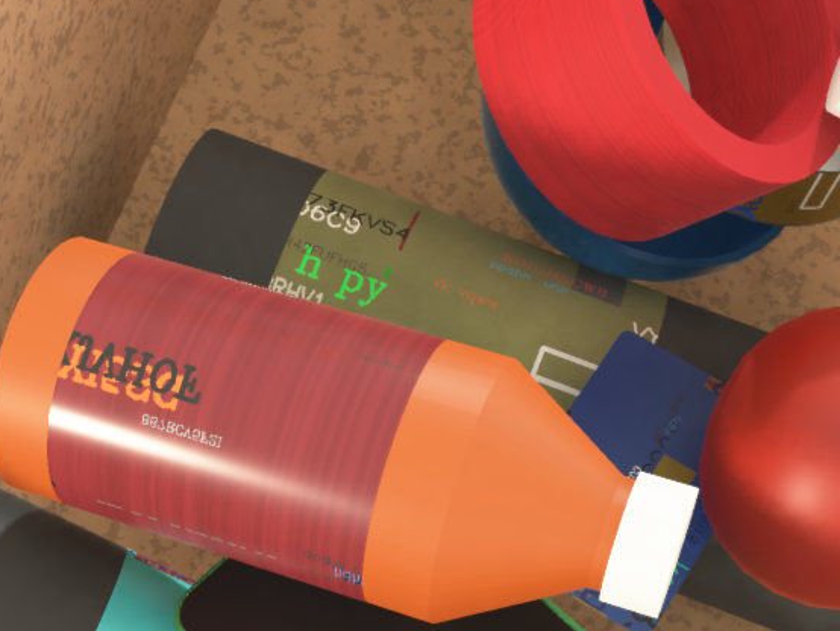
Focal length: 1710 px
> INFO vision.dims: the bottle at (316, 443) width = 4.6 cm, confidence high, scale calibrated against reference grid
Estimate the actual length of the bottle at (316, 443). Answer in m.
It's 0.119 m long.
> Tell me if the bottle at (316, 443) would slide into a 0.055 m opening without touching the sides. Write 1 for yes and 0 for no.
1
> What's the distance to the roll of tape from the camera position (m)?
Depth: 0.317 m.
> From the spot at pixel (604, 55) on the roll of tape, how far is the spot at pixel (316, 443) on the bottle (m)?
0.1 m
